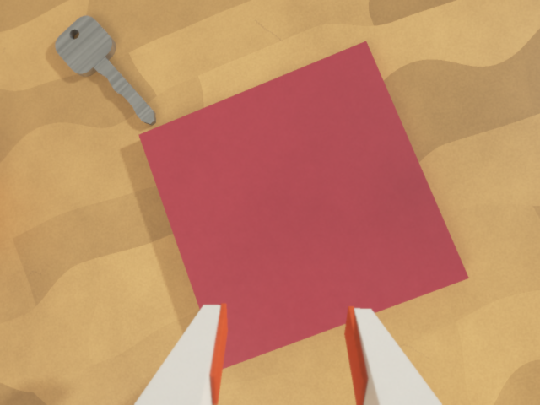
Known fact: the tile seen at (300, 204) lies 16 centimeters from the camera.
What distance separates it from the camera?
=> 16 centimeters
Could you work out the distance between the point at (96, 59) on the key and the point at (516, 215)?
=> about 17 centimeters
